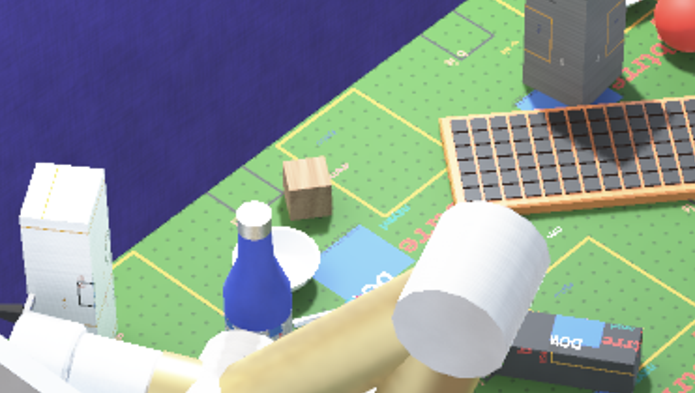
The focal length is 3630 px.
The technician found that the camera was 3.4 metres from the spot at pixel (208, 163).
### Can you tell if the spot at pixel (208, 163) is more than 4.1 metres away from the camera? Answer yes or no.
no

